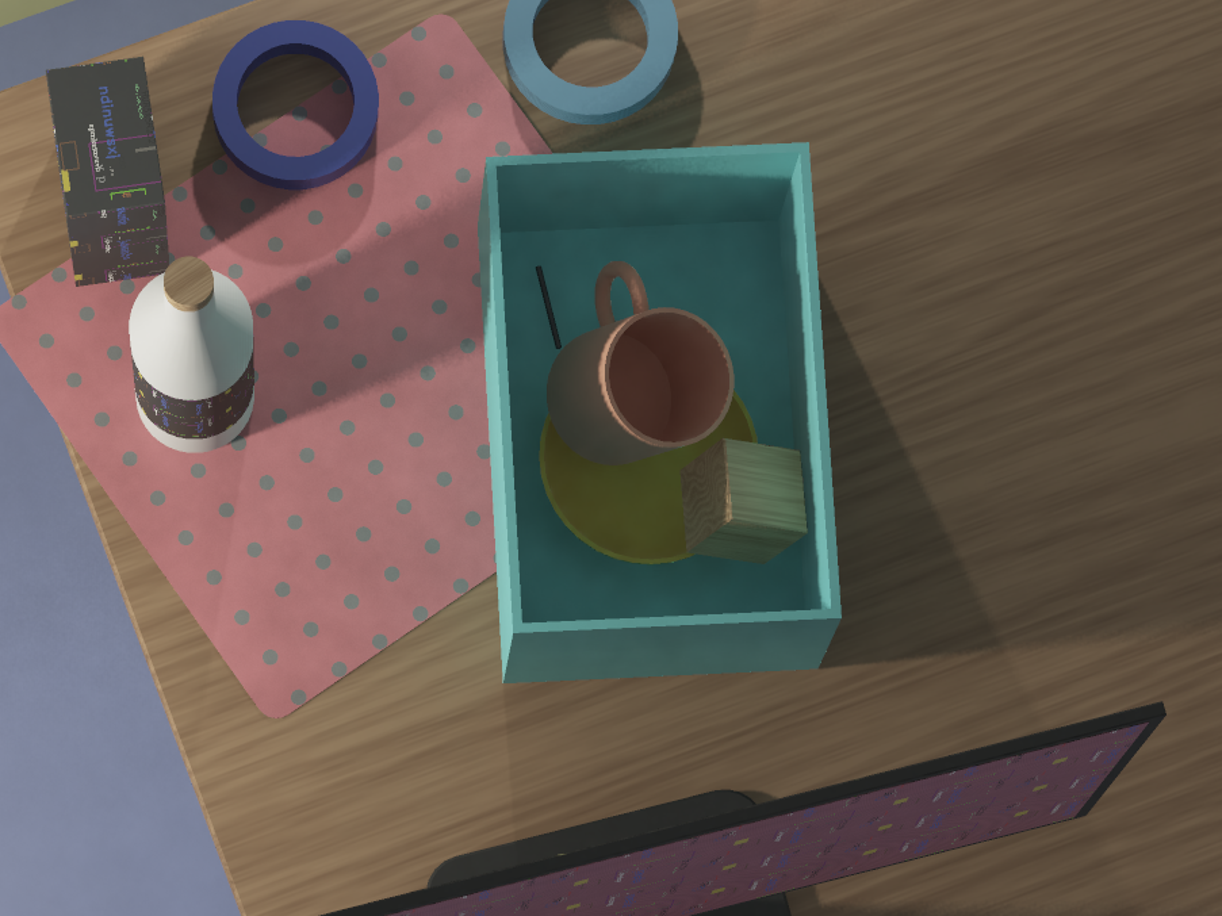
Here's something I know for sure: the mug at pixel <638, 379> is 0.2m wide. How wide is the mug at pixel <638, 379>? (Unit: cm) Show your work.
Actual size ≈ 20.0 cm (as stated)
No estimate is needed, so the answer is 20.0 cm.
